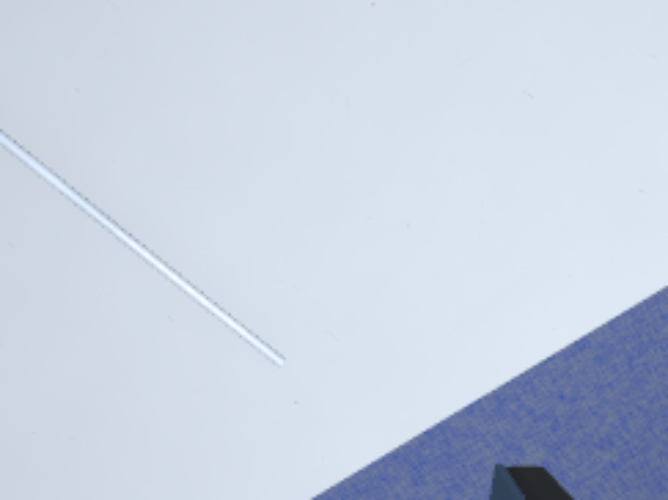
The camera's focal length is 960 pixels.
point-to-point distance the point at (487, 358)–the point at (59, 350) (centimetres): 21.1
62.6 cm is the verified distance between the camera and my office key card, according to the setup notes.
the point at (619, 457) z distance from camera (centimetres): 152.6
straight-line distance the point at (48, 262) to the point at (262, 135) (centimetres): 11.2
